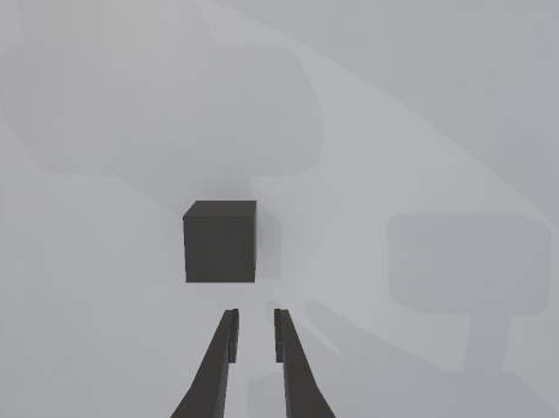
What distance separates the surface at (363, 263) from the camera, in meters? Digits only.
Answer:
0.183
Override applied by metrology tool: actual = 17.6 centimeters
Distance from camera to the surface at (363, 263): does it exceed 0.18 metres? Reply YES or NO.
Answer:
NO
